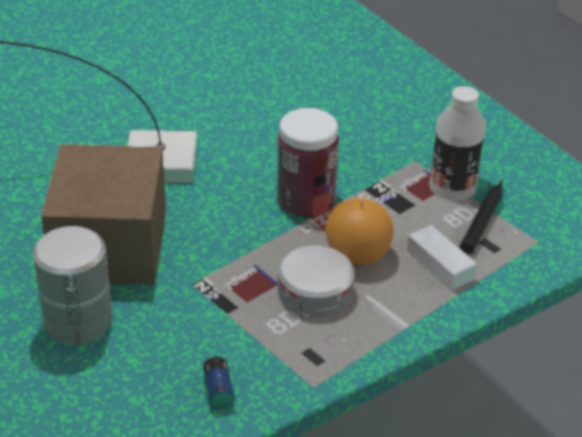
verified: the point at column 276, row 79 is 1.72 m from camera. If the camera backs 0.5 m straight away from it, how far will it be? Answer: 2.22 m.
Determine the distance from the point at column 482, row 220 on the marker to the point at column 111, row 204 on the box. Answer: Approximately 0.44 m.
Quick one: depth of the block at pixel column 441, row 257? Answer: Approximately 1.4 m.
